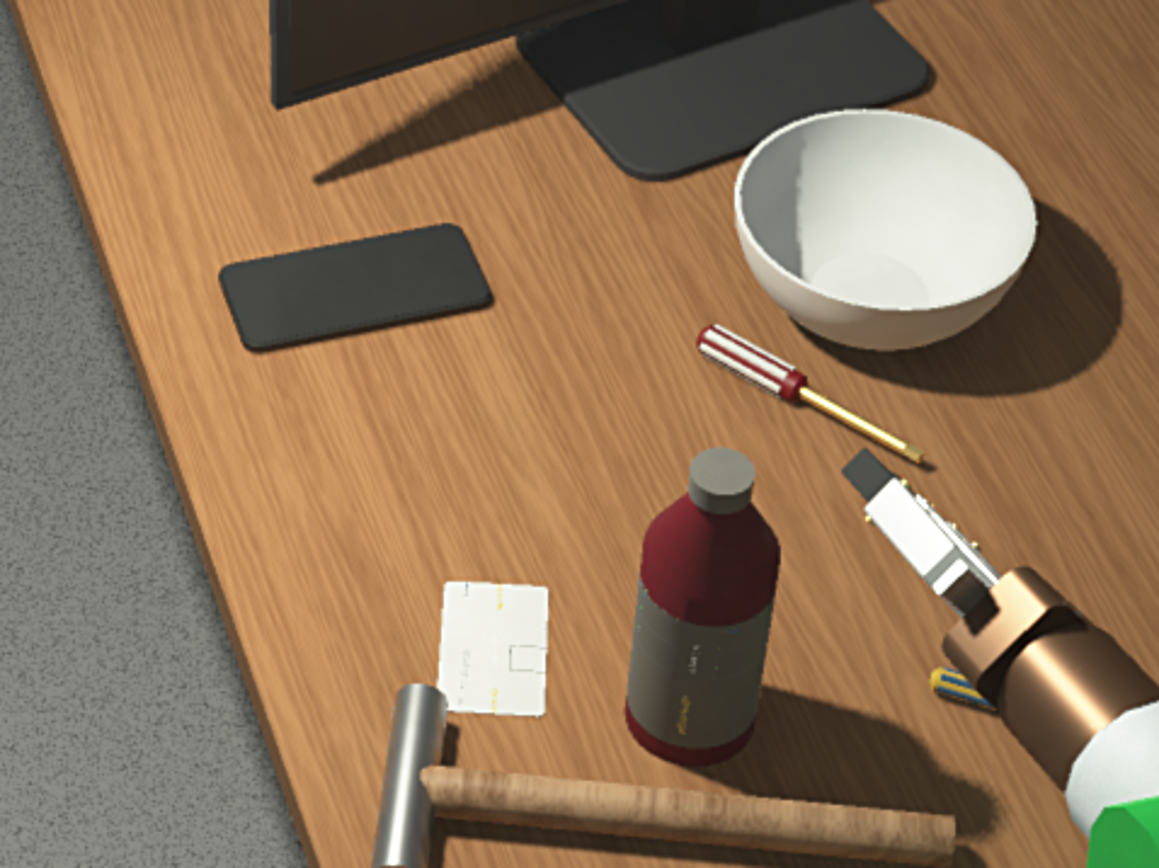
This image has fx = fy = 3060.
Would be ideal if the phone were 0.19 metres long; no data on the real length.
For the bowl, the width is 0.16 metres.
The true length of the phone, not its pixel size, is 0.14 metres.
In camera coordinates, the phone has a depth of 1.74 metres.
